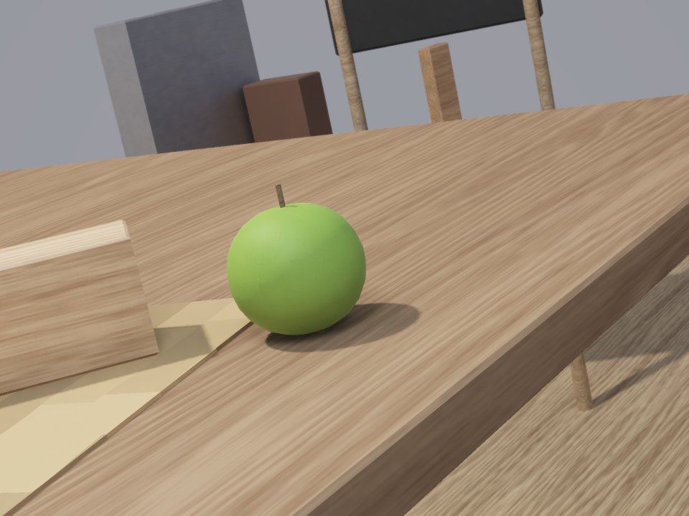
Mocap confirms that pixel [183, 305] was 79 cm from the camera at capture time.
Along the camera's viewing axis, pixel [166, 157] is 156 cm out.
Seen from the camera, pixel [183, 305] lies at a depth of 79 cm.
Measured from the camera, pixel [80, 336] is 68 cm away.
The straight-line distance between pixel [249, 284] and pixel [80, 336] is 10 cm.
